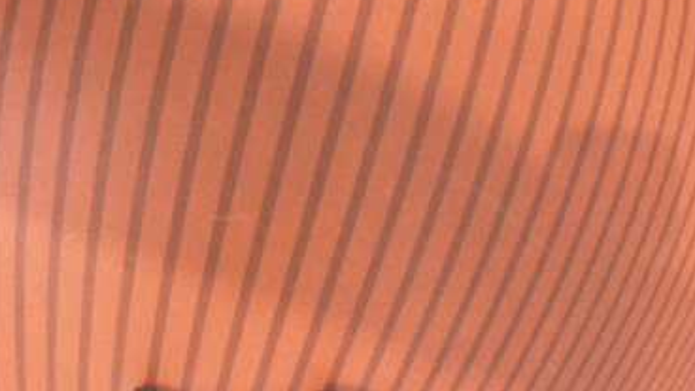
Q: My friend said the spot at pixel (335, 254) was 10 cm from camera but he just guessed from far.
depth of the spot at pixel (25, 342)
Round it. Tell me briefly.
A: The range from the camera to the spot at pixel (25, 342) is 14 cm.
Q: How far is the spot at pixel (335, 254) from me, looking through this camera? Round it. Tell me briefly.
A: The distance between the lens and the spot at pixel (335, 254) is 15 cm.
